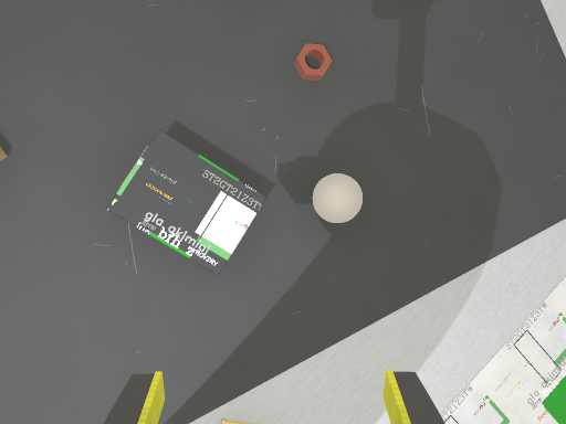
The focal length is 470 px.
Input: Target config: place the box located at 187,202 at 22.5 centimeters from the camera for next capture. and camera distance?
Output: about 34 centimeters
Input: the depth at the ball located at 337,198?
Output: about 35.8 centimeters
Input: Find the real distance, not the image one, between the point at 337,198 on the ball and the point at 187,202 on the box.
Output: about 11.2 centimeters
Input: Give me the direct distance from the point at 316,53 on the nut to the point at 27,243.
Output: about 27.1 centimeters
